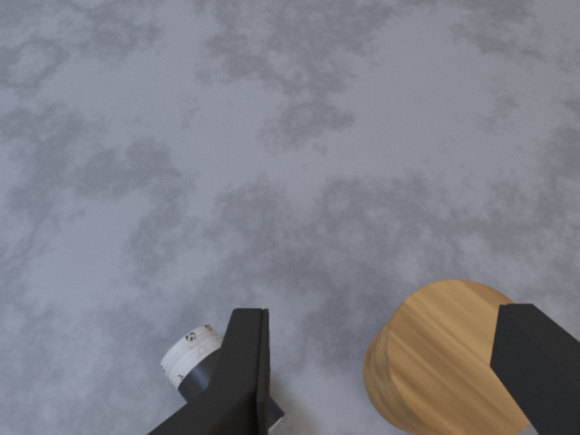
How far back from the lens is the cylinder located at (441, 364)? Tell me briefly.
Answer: Its depth is about 0.161 m.
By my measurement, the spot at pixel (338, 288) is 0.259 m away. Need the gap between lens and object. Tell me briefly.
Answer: 0.259 m from the camera.
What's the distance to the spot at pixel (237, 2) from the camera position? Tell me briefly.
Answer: The camera is 0.366 m from the spot at pixel (237, 2).
